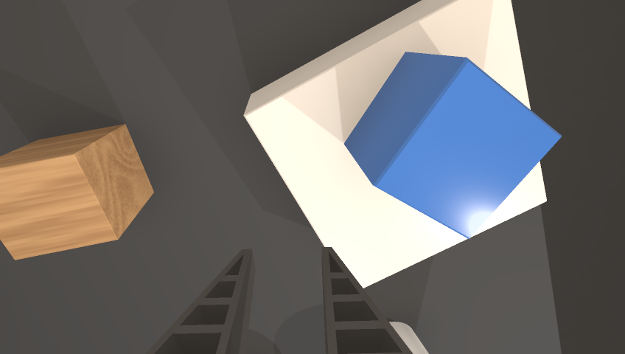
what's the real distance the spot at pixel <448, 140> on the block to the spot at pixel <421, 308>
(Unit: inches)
11.2 inches
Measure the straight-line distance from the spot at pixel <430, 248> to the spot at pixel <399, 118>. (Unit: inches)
4.8 inches
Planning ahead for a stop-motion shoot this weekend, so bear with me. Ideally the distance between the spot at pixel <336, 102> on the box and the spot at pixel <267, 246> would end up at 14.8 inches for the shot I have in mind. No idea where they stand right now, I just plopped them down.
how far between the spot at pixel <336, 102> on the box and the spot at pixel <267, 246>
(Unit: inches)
6.6 inches
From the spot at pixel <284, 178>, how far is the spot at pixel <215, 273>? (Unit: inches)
6.3 inches
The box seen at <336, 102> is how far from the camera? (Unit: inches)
6.7 inches
